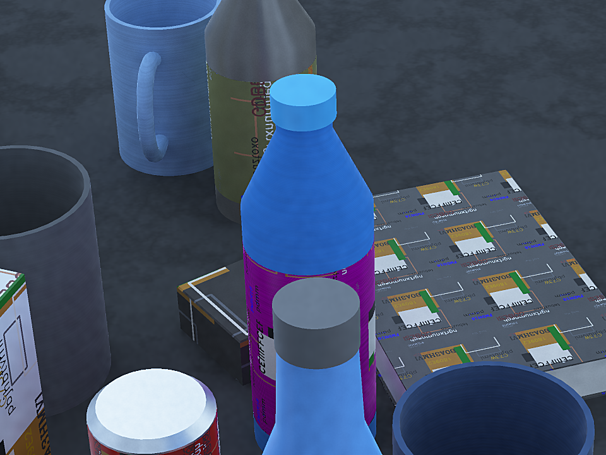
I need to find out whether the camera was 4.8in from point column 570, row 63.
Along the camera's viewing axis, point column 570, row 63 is 47.7in out.
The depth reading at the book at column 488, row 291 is 37.3in.
